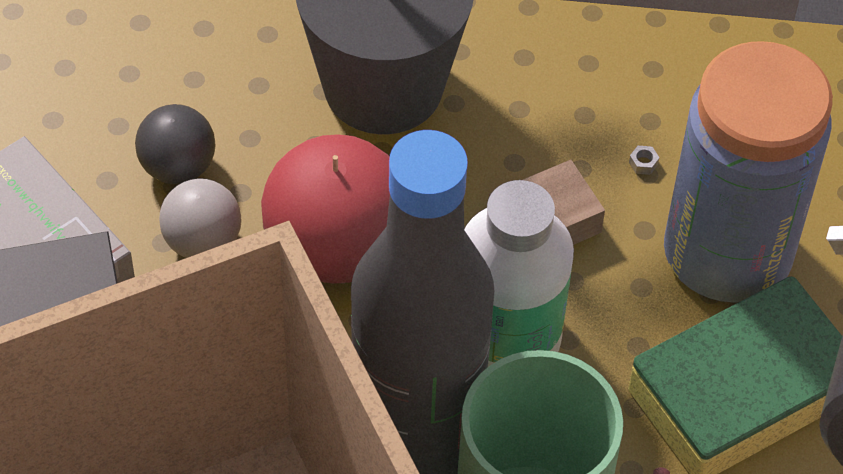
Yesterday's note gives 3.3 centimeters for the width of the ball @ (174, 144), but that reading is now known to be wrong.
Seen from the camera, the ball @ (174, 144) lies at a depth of 113.2 centimeters.
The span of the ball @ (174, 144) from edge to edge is 3.9 centimeters.
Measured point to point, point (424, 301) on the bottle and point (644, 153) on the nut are 27.2 centimeters apart.
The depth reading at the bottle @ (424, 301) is 93.8 centimeters.
